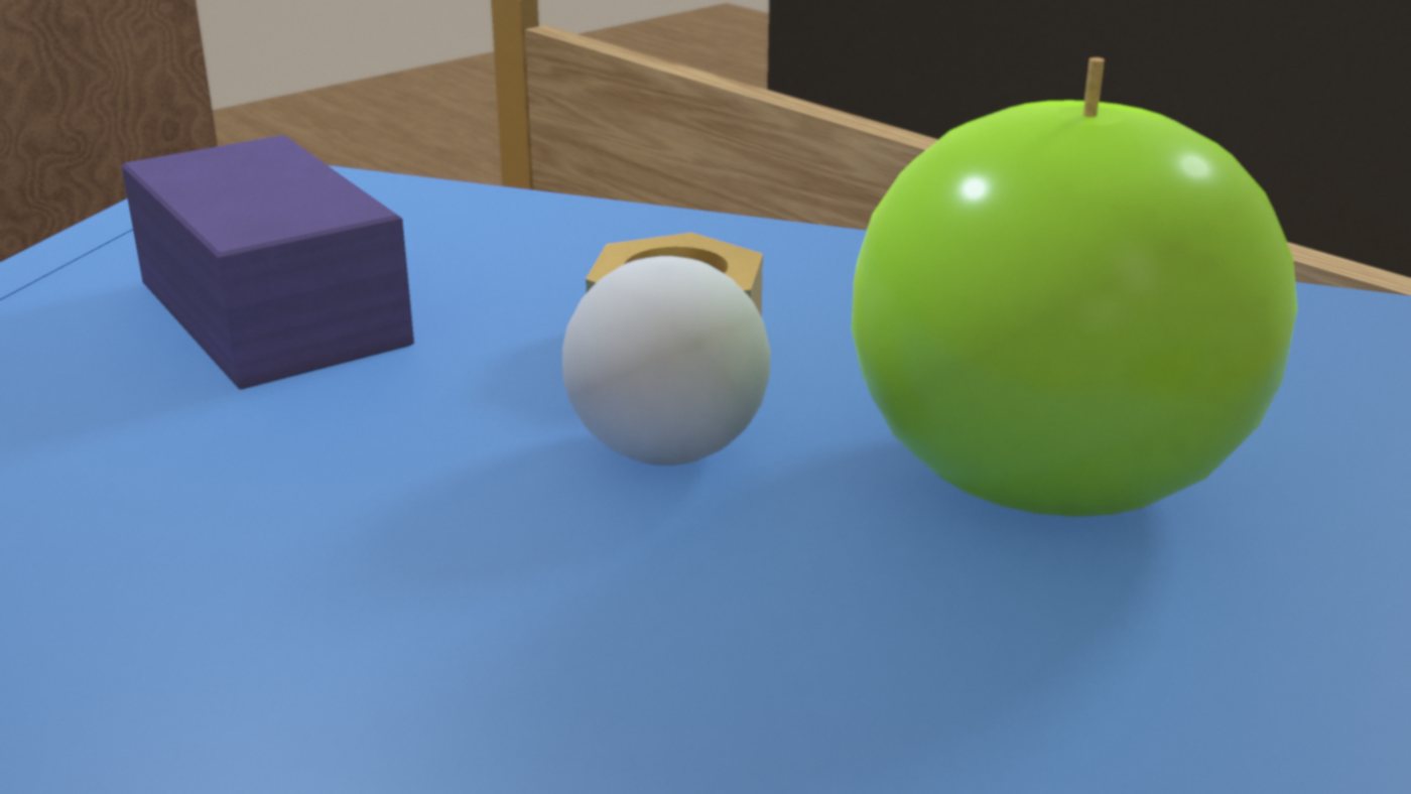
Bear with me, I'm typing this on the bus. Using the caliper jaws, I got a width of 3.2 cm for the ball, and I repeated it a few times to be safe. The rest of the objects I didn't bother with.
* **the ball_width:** 3.2 cm.
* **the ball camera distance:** 22.5 cm.
